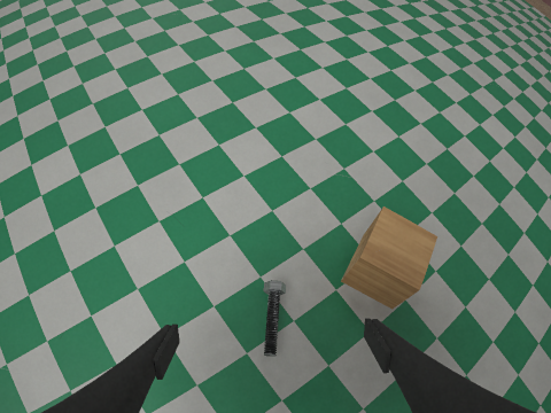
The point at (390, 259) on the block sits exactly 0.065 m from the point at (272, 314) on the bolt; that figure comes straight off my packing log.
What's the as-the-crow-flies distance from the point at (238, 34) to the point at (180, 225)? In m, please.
0.199
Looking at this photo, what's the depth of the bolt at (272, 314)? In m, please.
0.18
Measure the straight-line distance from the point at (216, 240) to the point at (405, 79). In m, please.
0.227
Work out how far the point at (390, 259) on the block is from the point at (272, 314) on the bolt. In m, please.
0.065
